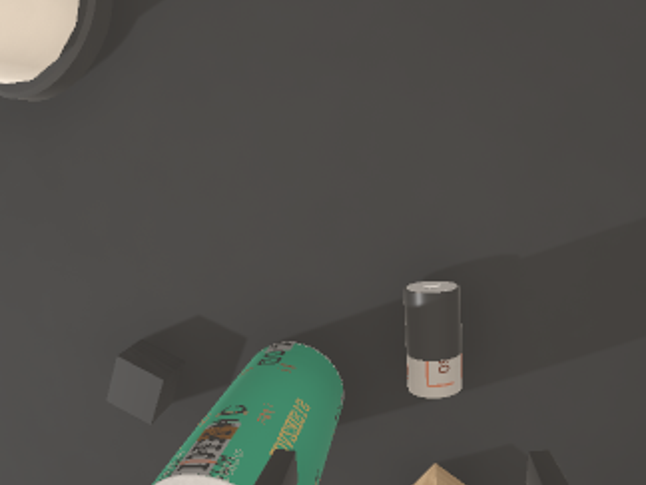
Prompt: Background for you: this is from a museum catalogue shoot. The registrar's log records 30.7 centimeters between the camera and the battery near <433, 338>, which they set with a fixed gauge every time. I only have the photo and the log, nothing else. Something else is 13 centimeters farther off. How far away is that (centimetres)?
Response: 43.7 centimeters

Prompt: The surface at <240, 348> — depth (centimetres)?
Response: Approx. 36.5 centimeters

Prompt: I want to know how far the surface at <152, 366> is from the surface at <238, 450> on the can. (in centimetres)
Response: Approx. 15.5 centimeters

